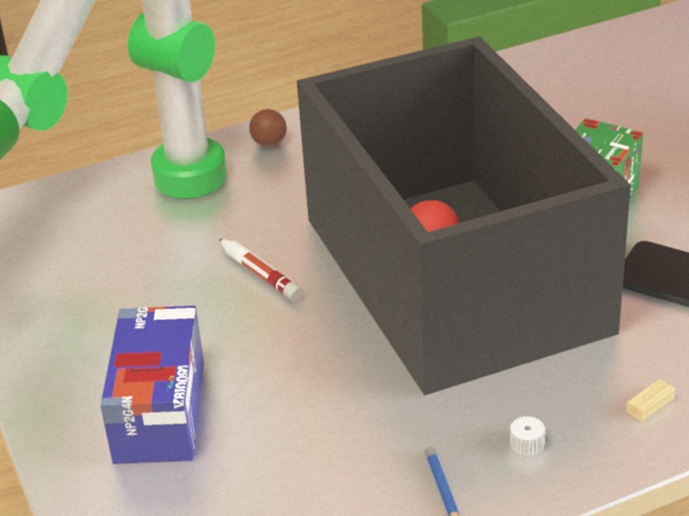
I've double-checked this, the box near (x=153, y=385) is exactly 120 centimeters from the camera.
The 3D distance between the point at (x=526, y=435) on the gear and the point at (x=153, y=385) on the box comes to 31.4 centimeters.
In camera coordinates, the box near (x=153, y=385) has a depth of 120 centimeters.
